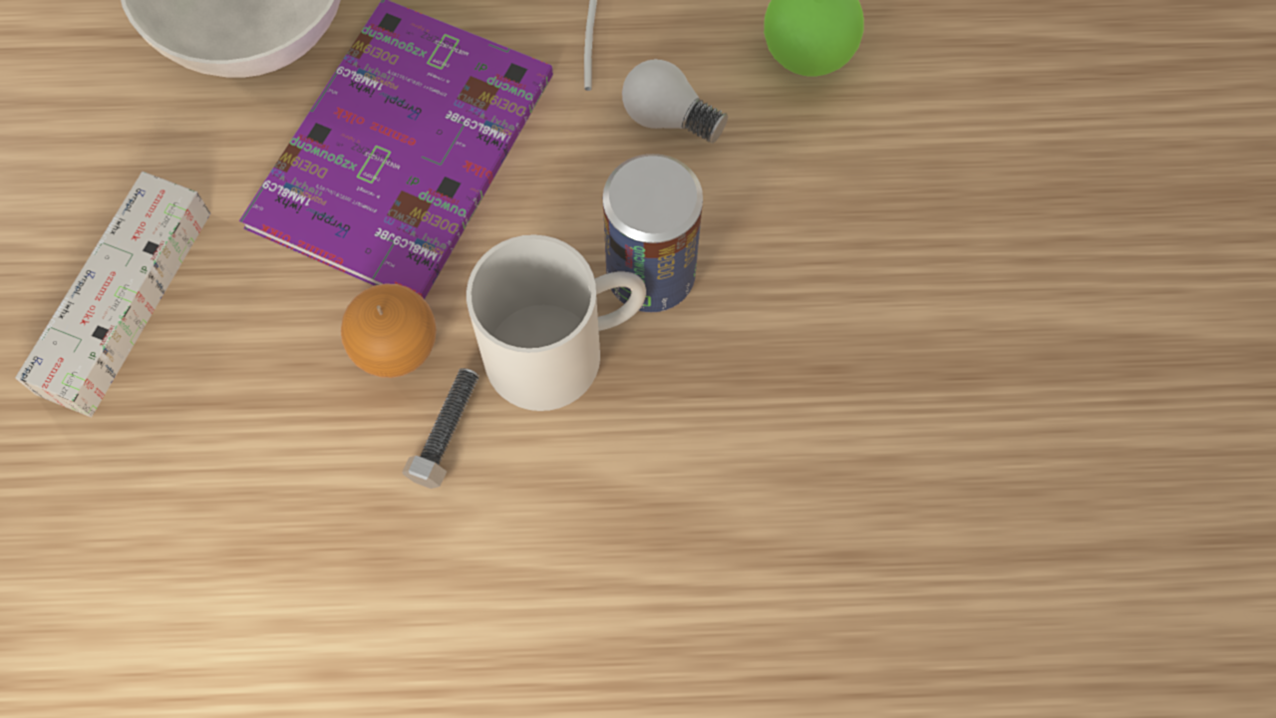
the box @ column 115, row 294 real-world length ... 17.9 cm
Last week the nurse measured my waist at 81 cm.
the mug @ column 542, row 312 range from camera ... 97.1 cm
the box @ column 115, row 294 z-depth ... 94.1 cm
